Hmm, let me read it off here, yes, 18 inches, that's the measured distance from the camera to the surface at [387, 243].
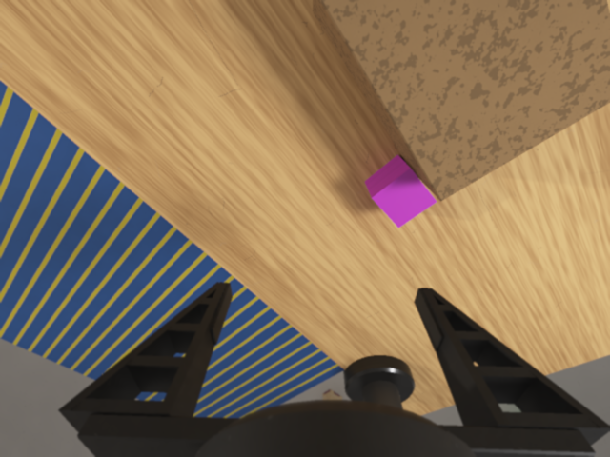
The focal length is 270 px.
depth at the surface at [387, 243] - 18 inches
